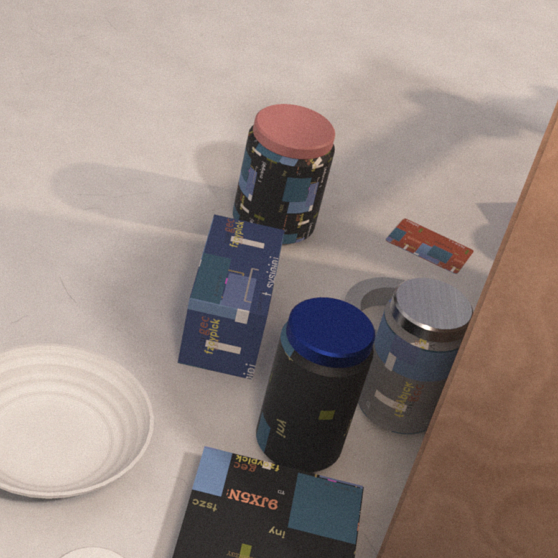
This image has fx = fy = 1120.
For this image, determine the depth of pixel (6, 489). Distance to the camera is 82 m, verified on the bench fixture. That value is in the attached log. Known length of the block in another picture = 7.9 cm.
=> Roughly 82 cm. The 82 m figure must have the wrong number or unit.
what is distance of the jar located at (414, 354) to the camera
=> Approx. 92.2 cm.
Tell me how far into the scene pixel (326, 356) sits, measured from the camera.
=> Approx. 84.5 cm.
